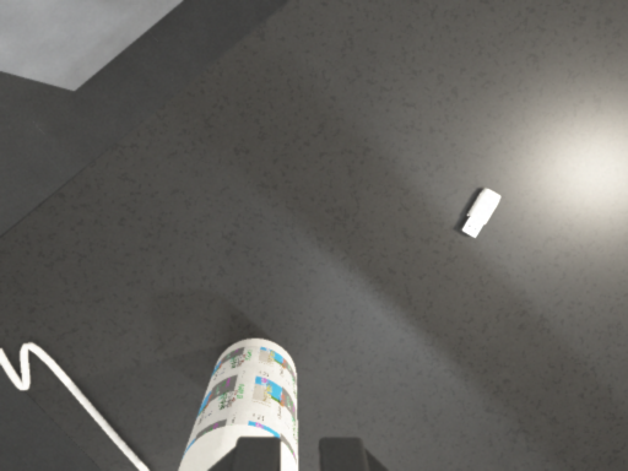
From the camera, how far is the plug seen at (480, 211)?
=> 0.369 m.
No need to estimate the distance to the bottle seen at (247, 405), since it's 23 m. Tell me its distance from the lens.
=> I think there's been a mix-up: it looks like 0.286 m, not 23 m.
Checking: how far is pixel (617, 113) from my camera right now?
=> 0.369 m.
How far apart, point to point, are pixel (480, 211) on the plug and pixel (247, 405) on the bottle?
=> 0.219 m.
